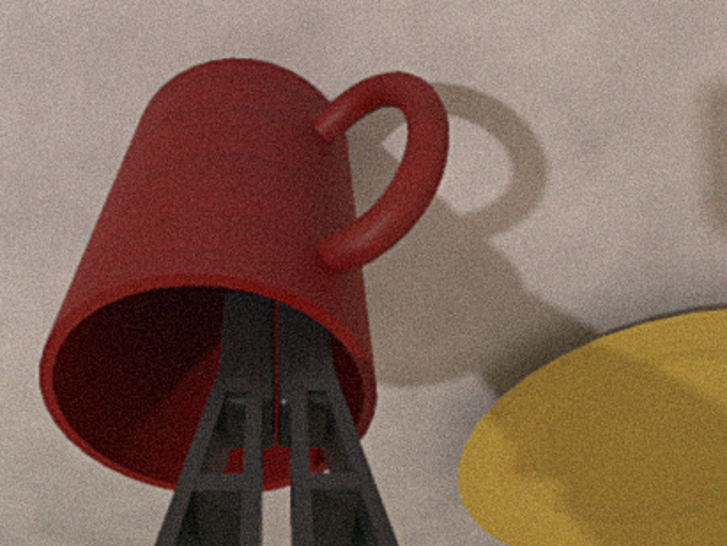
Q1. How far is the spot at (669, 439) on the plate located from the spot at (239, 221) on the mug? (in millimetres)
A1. 292 millimetres

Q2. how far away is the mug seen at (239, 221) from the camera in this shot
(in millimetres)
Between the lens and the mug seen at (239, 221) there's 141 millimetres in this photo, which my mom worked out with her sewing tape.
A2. 141 millimetres

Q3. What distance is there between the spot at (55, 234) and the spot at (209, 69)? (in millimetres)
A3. 99 millimetres

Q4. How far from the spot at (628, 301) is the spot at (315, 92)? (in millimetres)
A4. 166 millimetres

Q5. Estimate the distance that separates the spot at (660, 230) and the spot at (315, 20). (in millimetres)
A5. 159 millimetres

